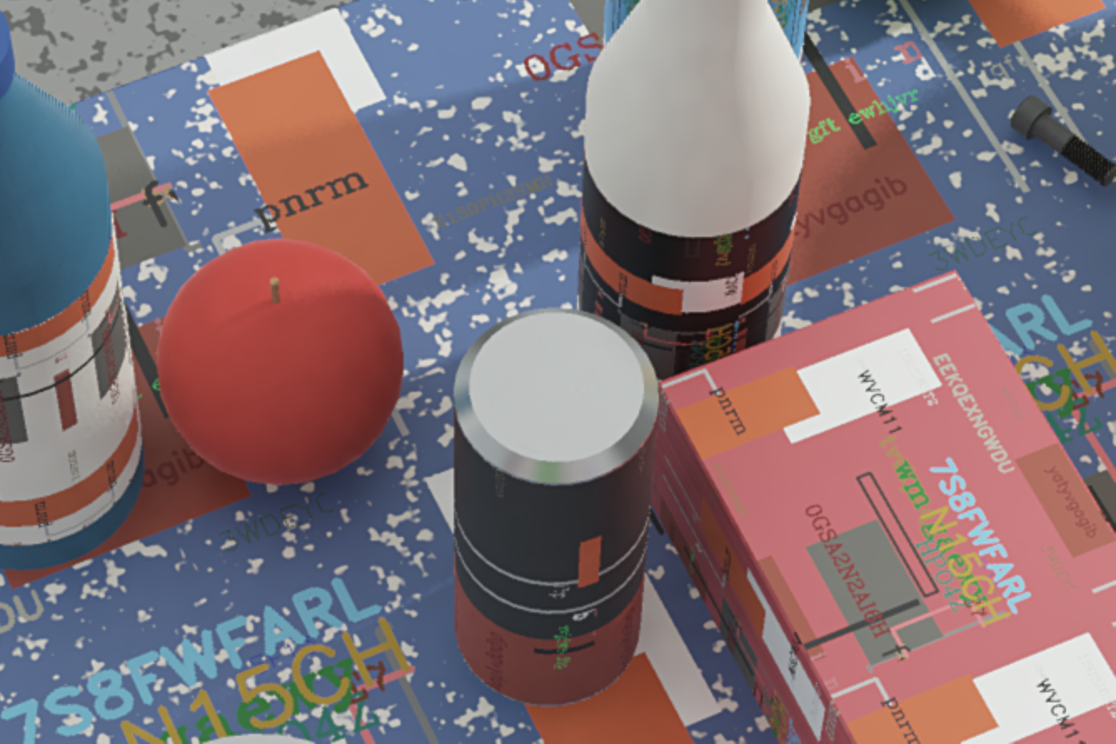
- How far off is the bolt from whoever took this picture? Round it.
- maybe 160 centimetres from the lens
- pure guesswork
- approx. 119 centimetres
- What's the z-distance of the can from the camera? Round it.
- approx. 100 centimetres
